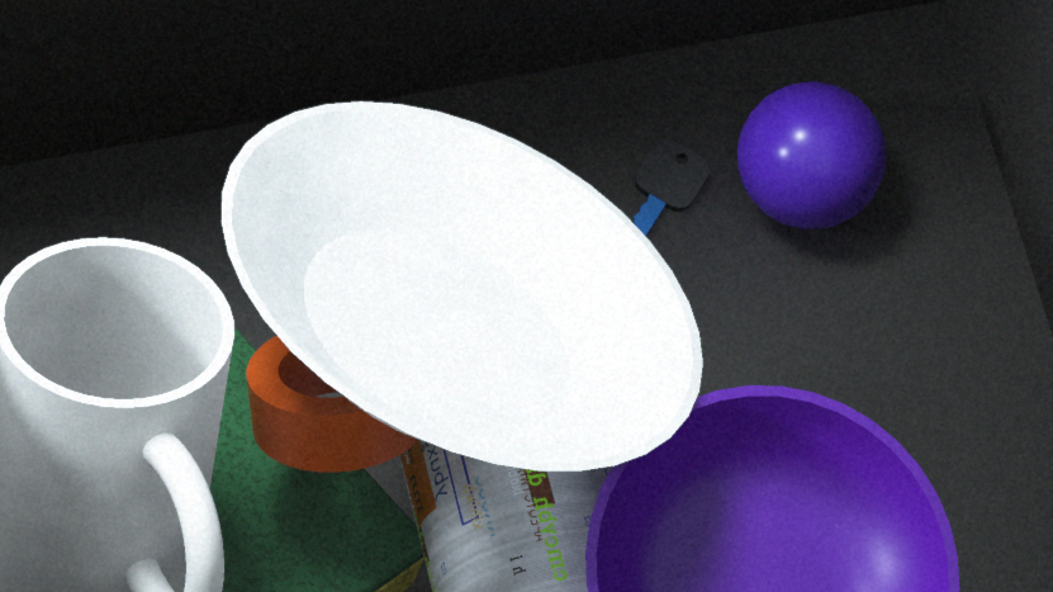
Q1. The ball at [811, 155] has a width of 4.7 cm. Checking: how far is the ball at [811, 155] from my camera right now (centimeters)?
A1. 116 cm

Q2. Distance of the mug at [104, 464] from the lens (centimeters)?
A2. 97.2 cm

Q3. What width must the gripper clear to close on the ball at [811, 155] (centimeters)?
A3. 4.7 cm

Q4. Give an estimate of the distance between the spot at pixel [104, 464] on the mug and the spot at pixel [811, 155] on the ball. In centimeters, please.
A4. 30 cm

